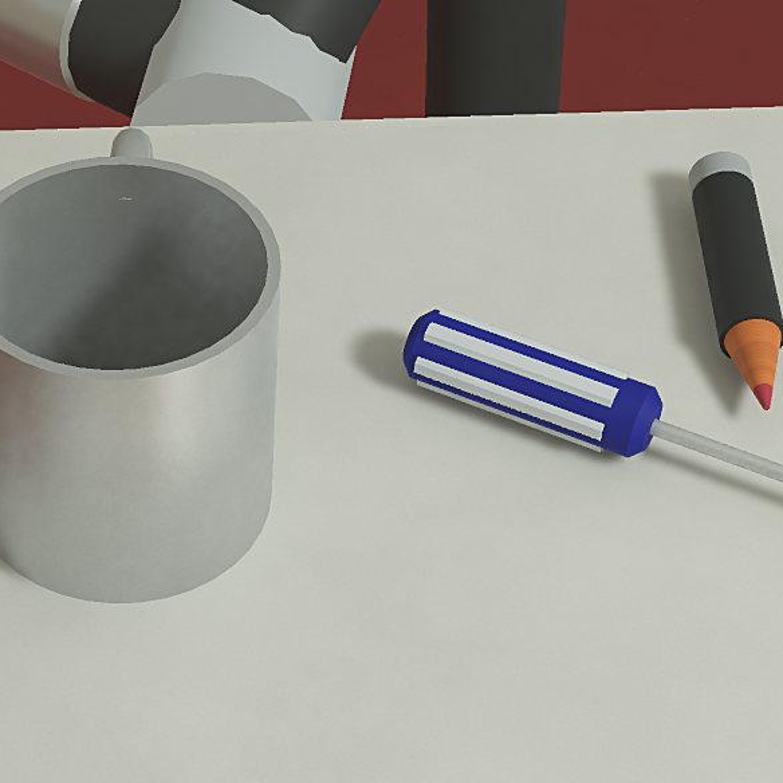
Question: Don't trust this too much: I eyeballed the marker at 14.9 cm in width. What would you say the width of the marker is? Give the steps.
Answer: Depth ≈ 64.1 cm
Edge pixels: (710, 287), (773, 274)
Apparent span = √((773 − 710)² + (287 − 274)²) = 64 px
Focal length ≈ 2430 px
Physical span = depth × apparent span / focal length = 64.1 × 64 / 2430 = 1.7 cm
